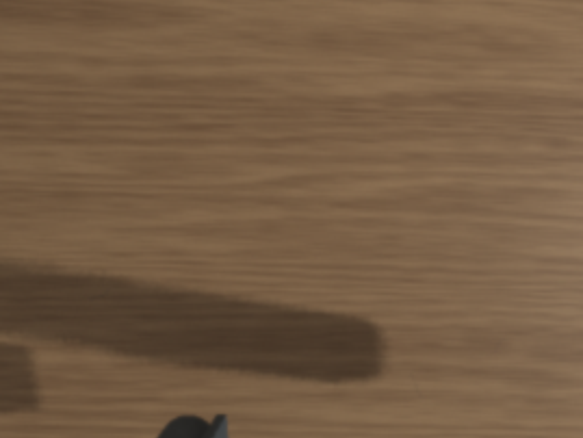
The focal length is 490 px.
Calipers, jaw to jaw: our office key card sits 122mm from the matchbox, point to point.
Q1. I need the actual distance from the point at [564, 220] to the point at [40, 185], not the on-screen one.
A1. roughly 123mm

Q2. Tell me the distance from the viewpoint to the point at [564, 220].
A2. roughly 111mm

